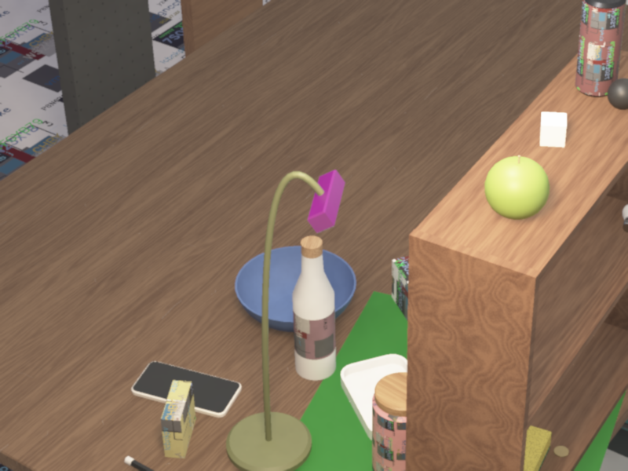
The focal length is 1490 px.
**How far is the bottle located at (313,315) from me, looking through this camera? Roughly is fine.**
2.1 metres

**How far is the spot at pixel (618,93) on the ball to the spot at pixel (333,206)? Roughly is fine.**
0.4 metres

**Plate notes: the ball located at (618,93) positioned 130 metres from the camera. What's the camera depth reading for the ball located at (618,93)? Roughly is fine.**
I think there's been a mix-up: it looks like 1.8 metres, not 130 metres.

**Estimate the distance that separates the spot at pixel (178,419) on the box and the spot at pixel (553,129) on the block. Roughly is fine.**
0.6 metres

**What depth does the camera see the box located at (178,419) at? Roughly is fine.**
2 metres

